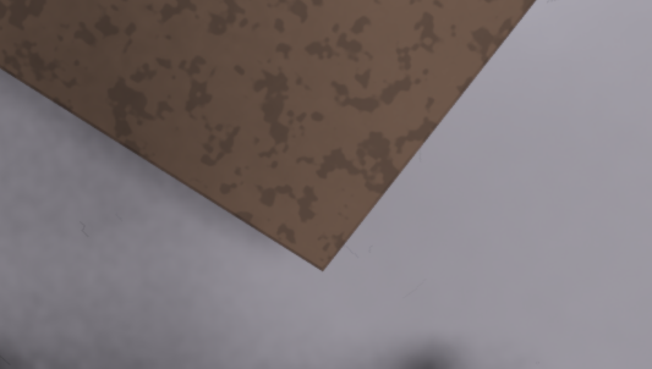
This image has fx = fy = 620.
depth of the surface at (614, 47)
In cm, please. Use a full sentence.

The surface at (614, 47) sits 13.1 cm from the camera.

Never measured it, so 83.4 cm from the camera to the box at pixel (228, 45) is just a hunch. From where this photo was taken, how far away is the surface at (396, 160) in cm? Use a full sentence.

The surface at (396, 160) is at a depth of 10.3 cm.

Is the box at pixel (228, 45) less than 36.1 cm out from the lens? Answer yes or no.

yes

